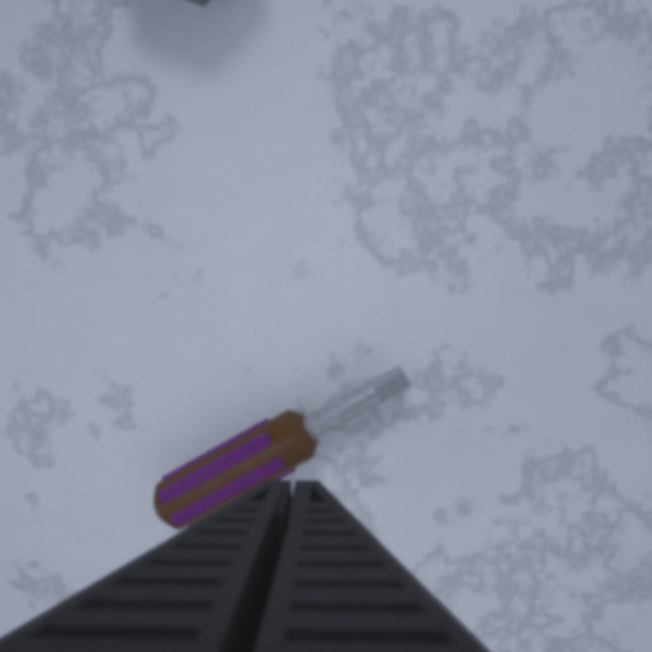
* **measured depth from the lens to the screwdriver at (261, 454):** 13 cm.
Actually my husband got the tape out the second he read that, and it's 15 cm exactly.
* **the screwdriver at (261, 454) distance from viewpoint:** 15 cm.
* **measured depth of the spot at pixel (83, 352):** 17 cm.
